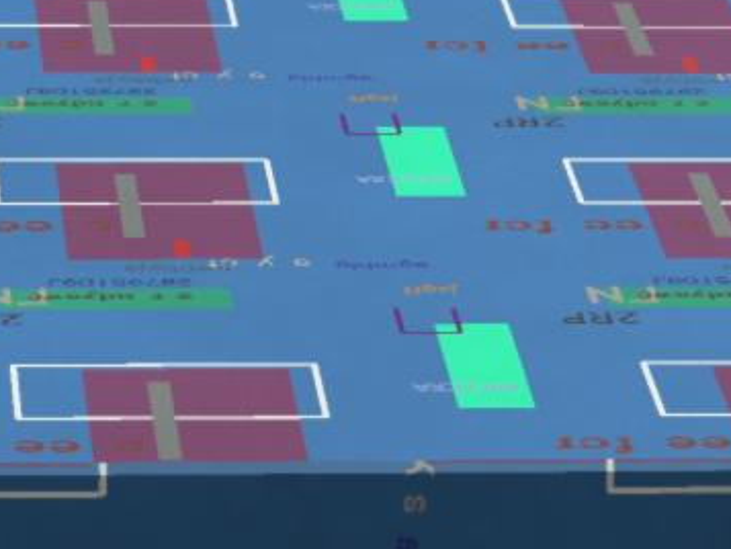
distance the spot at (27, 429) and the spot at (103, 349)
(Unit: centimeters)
2.1
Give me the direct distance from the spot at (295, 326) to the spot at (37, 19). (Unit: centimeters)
9.5
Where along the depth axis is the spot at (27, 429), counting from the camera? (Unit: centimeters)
50.4
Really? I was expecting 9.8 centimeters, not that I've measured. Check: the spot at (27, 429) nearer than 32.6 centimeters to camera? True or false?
false
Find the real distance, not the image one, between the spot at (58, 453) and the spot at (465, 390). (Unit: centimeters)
4
